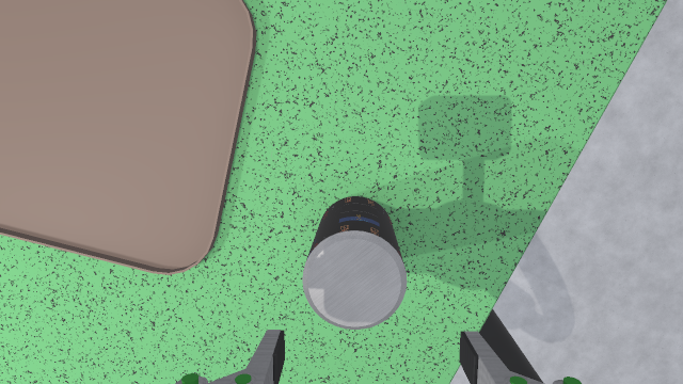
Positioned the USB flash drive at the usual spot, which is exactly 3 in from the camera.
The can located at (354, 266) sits 10 in from the camera.
